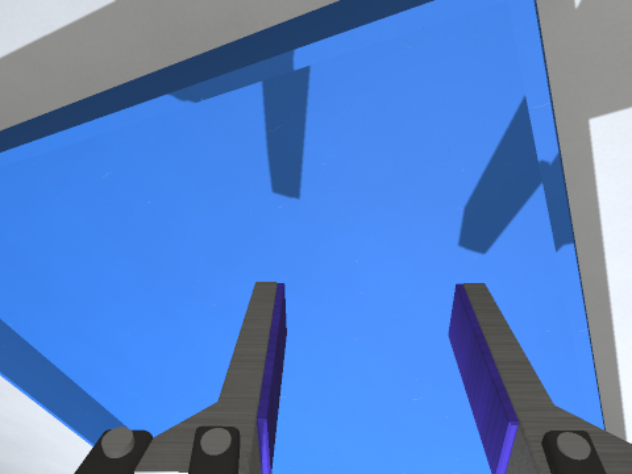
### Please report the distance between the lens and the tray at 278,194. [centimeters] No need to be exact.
roughly 14 centimeters

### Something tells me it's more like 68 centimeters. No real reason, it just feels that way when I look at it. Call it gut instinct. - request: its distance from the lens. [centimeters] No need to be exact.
roughly 14 centimeters

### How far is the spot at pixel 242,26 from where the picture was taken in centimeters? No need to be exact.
roughly 11 centimeters

